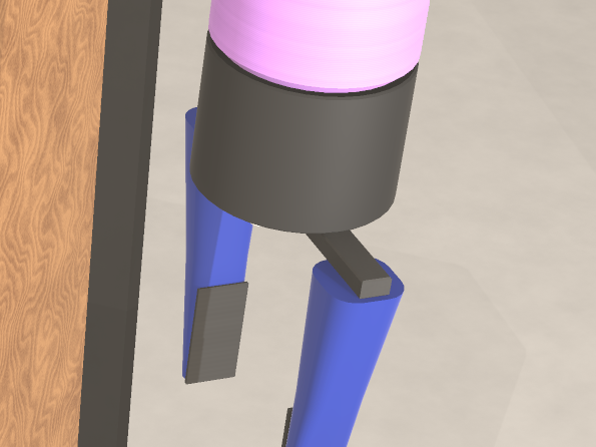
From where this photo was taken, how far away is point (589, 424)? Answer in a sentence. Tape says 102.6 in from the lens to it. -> It's 102.6 in away.
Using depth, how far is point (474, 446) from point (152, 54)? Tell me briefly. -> 25.6 in
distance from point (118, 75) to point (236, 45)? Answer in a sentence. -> It comes to 52.7 in.
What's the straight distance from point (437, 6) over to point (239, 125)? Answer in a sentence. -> It comes to 104 in.
